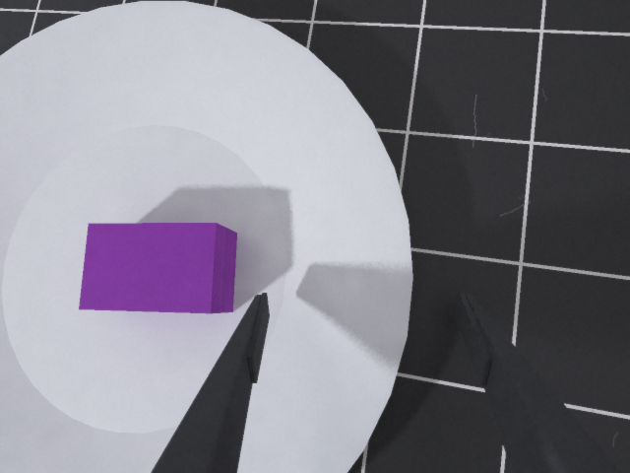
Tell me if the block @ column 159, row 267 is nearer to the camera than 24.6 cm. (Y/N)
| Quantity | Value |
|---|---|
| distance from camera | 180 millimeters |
Y

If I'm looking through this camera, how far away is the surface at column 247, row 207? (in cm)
around 20.7 cm

